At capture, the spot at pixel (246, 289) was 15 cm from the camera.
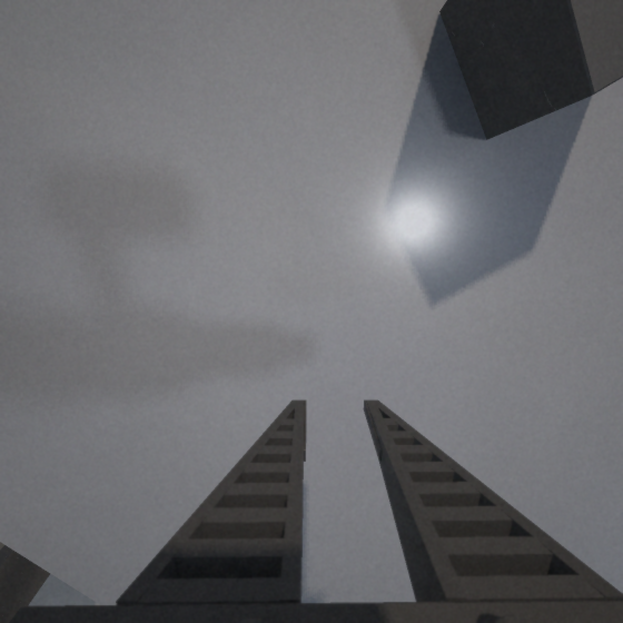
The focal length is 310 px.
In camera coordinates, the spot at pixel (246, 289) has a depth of 15 cm.
